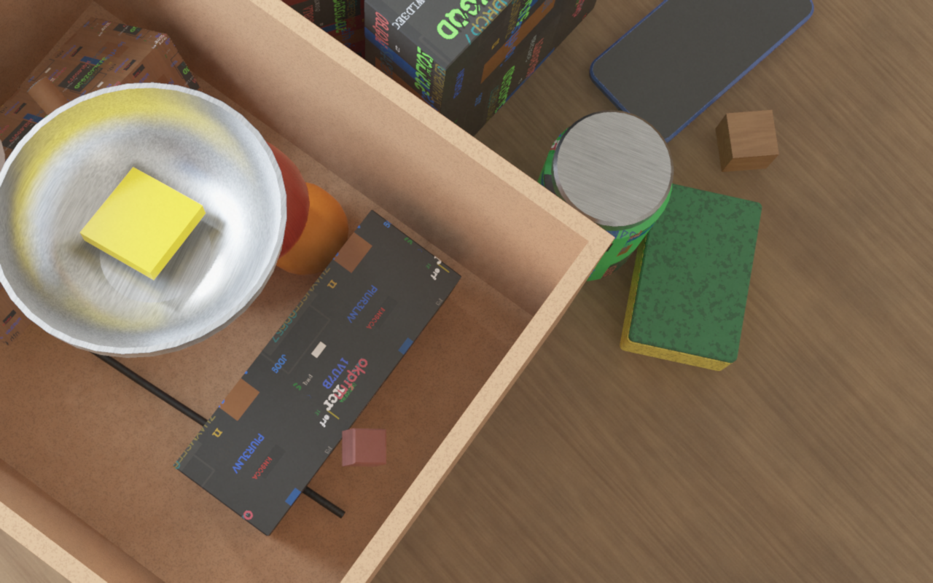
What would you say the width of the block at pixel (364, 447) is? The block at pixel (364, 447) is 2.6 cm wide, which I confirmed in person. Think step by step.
True size = 2.6 cm, as given
Answer: 2.6 cm
